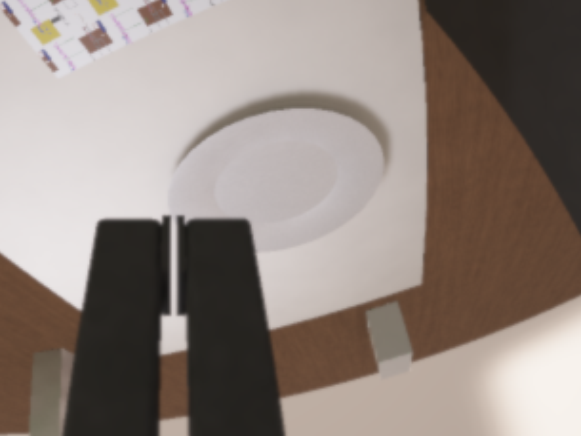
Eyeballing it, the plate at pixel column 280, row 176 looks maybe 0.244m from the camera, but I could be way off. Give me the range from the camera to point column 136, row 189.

0.49m

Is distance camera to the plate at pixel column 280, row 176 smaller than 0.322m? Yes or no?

No

